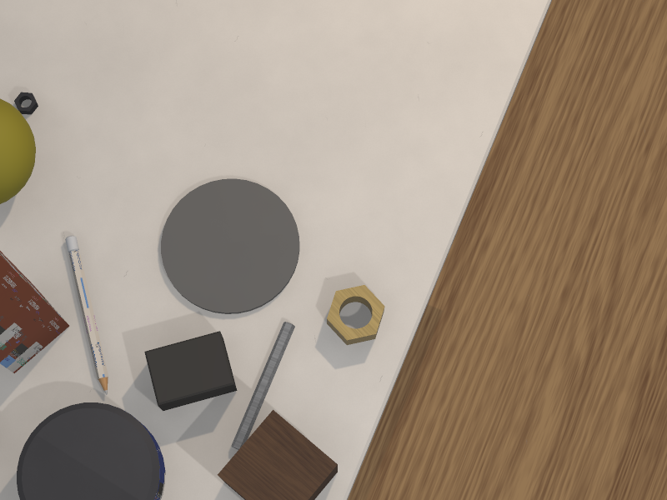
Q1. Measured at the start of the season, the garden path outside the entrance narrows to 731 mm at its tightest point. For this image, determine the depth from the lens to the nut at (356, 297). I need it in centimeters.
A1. 83.1

